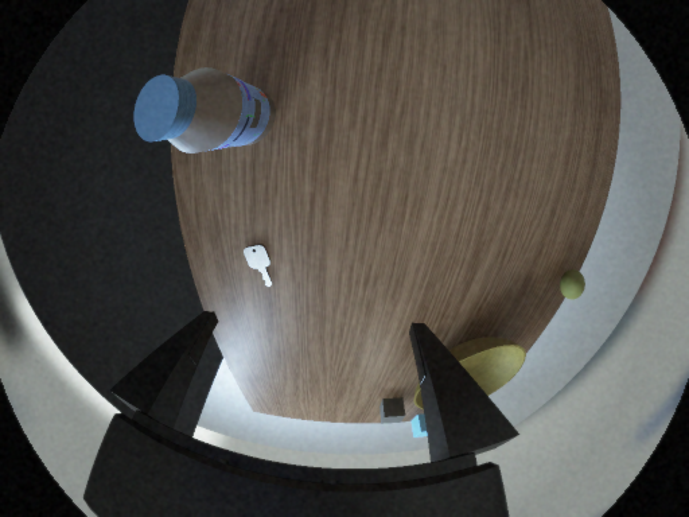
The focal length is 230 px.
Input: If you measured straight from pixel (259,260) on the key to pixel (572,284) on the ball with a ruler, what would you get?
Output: about 39cm
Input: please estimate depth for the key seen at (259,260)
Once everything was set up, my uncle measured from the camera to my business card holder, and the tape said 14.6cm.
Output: about 20.9cm
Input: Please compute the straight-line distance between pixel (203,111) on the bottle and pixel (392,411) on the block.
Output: about 45.1cm
